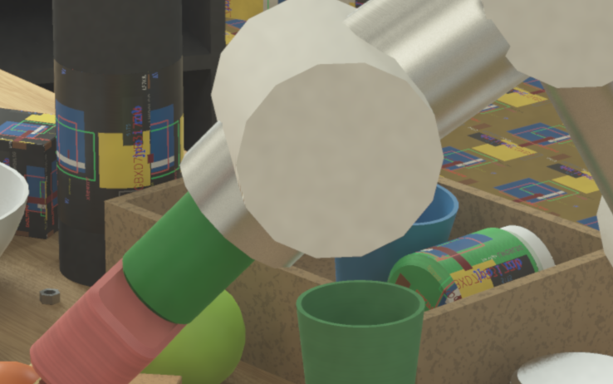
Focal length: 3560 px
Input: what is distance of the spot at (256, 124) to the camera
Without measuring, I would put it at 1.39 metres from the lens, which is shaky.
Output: approximately 1.85 metres
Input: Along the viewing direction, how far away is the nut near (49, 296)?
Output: approximately 2.42 metres
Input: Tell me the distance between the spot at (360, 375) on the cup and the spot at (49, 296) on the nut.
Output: approximately 0.37 metres
